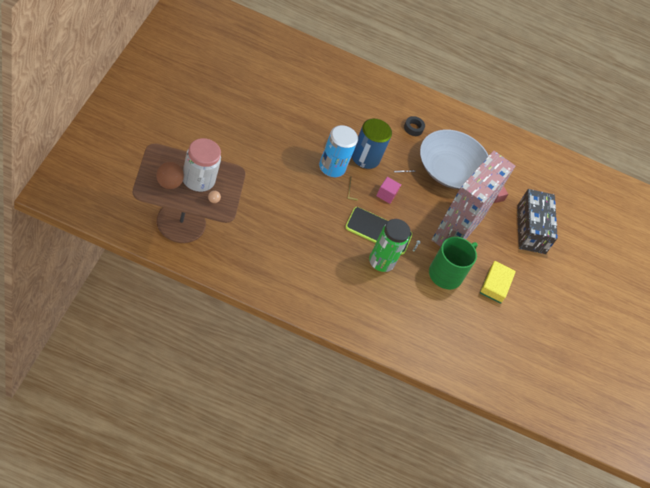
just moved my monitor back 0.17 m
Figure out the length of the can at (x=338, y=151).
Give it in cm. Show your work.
Distance from the camera ≈ 252.0 cm
Endpoints: (328, 175), (348, 126)
Apparent span = √((348 − 328)² + (175 − 126)²) = 53 px
Focal length ≈ 1070 px
Physical span = distance from the camera × apparent span ÷ focal length = 252.0 × 53 ÷ 1070 = 12.5 cm
